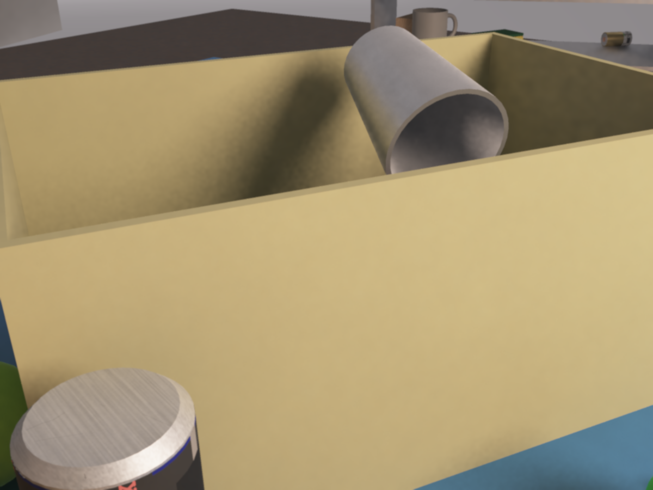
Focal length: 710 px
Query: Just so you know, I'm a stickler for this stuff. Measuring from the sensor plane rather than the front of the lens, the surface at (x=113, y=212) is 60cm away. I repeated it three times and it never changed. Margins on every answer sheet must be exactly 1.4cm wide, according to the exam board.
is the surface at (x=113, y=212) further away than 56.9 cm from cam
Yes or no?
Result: yes
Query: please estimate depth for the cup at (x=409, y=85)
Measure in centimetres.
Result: around 48.3 cm
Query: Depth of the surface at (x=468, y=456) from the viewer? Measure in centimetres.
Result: around 43.8 cm
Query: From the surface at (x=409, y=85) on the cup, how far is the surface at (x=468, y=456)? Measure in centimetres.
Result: around 24.5 cm
